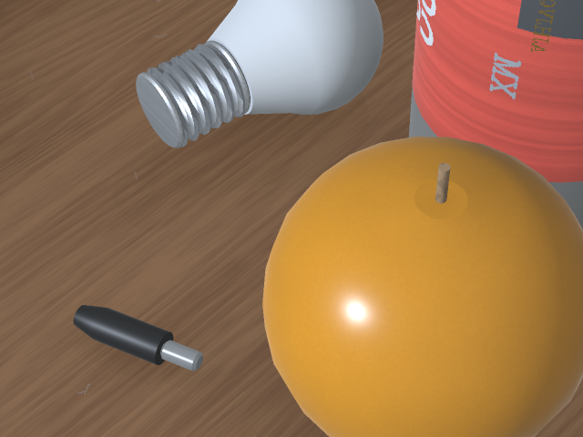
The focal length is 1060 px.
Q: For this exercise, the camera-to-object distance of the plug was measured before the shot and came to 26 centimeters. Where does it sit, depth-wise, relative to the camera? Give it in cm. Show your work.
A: Depth = 26.0 cm (as stated)
Answer: 26.0 cm
